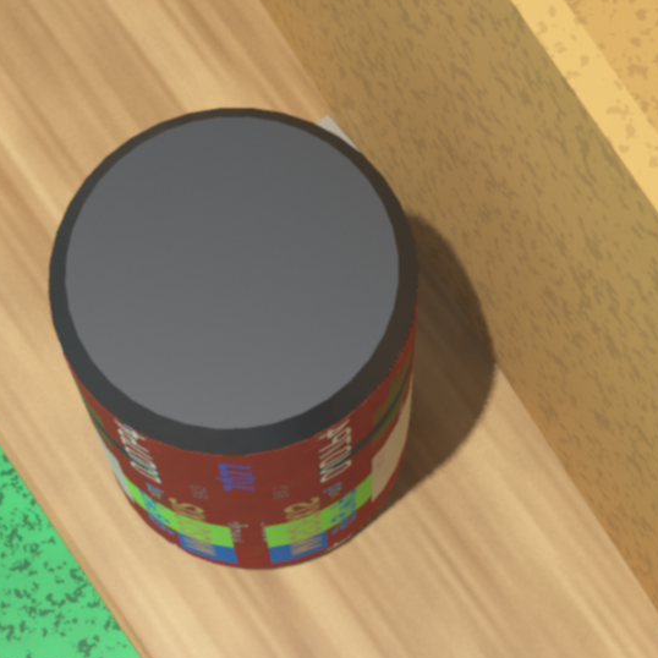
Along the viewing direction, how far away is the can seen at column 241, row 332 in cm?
Estimated at 42 cm.
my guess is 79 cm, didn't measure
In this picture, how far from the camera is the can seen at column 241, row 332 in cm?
Its depth is about 42 cm.
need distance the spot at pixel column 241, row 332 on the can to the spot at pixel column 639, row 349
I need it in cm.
About 8 cm apart.
